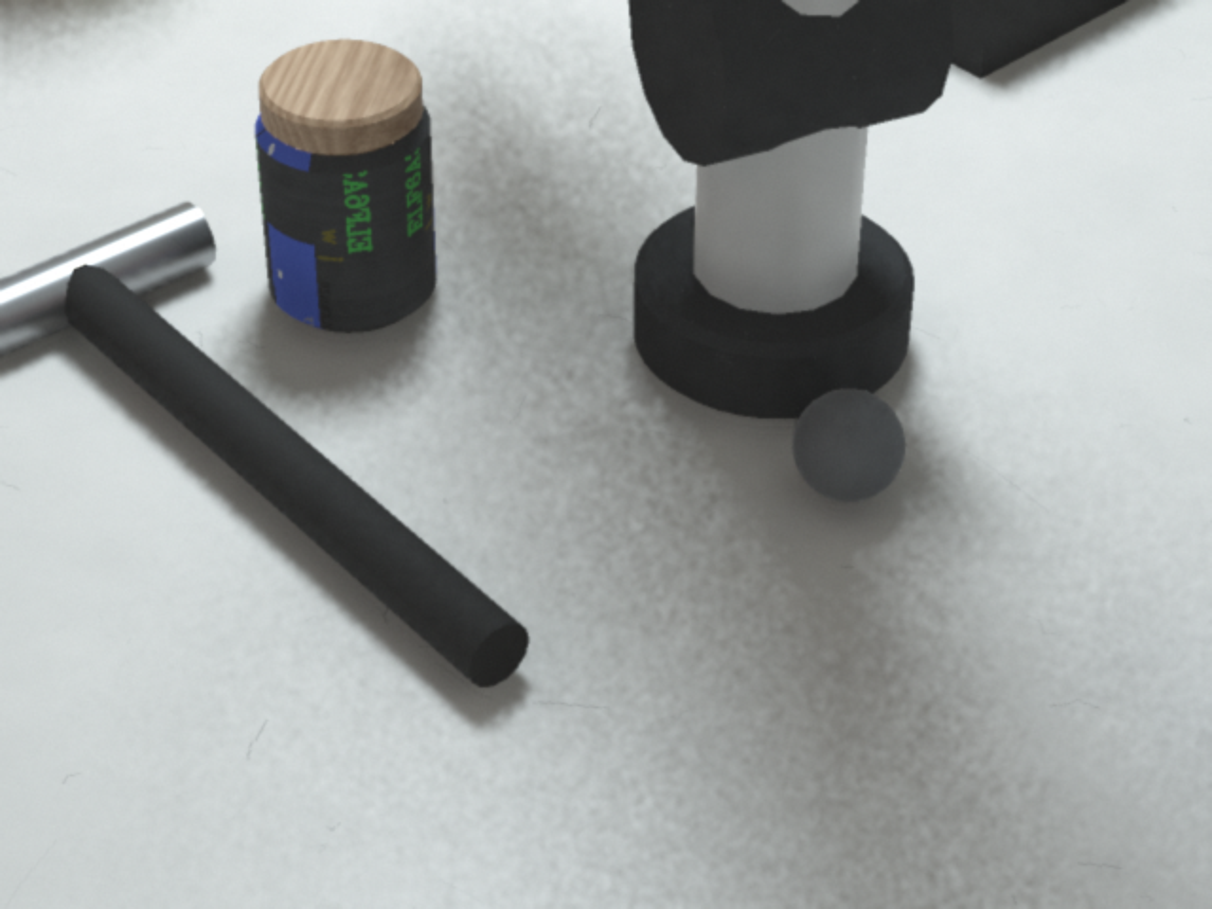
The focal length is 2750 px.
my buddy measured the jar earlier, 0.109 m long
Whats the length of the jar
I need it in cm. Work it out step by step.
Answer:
Actual size = 10.9 cm (your figure)
There's nothing to calculate: the length is 10.9 cm.
